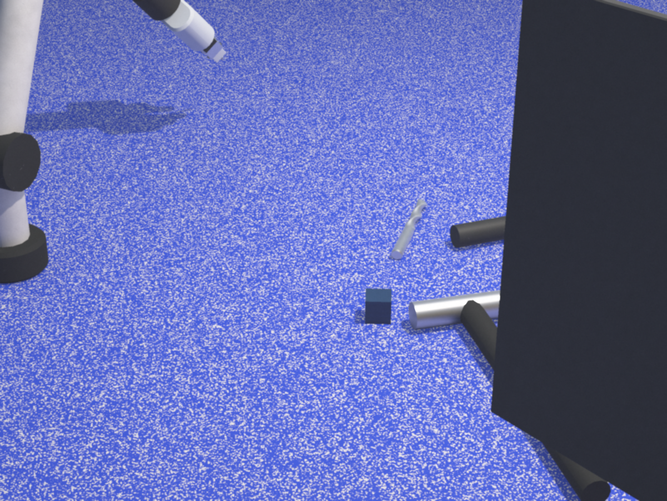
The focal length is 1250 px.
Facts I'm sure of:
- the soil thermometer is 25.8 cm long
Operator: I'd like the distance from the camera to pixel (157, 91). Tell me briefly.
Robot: Approximately 172.9 cm.
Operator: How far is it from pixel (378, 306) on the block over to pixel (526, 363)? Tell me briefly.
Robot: About 32.5 cm.
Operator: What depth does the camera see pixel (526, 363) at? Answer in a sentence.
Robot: Its depth is about 87.4 cm.
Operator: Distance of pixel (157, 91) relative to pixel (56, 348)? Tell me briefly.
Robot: Somewhere around 65.4 cm.
